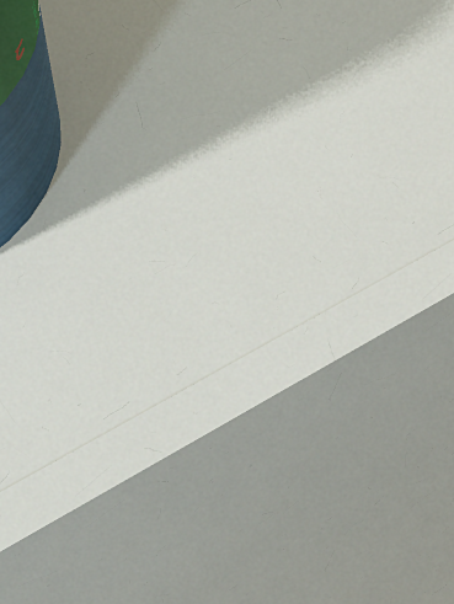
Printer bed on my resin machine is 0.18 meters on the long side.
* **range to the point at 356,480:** 0.39 meters
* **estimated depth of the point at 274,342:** 0.34 meters
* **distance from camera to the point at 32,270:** 0.36 meters
